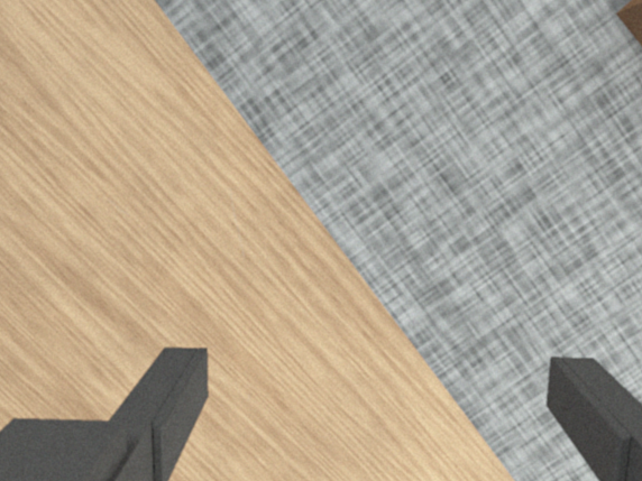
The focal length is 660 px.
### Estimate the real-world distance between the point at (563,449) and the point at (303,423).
Approximately 12.6 cm.

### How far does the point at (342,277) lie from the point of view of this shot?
Approximately 30.5 cm.

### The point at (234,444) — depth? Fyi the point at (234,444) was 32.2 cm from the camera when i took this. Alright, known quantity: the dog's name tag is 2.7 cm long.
32.2 cm.

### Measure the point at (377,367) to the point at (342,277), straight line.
Approximately 4.7 cm.

